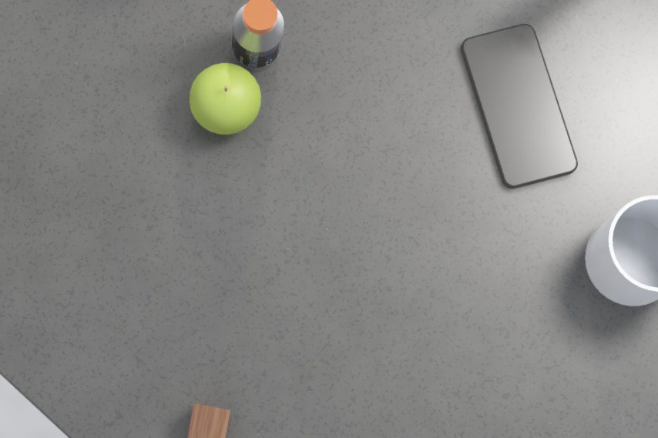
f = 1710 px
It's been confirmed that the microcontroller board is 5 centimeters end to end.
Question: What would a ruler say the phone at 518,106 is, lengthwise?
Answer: around 15 centimeters

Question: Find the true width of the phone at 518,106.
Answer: around 7 centimeters

